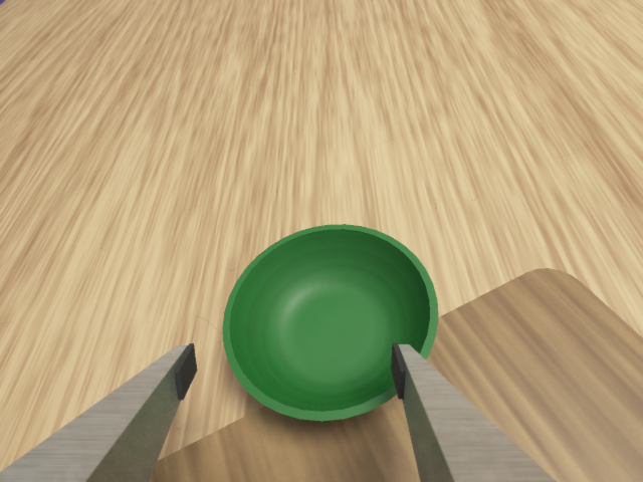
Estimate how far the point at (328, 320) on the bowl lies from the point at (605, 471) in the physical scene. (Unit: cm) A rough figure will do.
The point at (328, 320) on the bowl and the point at (605, 471) are 11cm apart.

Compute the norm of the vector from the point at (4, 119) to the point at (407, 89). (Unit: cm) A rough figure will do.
The 3D distance between the point at (4, 119) and the point at (407, 89) comes to 37cm.

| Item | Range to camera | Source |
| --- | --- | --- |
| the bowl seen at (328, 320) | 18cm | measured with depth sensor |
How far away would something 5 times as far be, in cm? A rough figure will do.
It works out to 90cm.

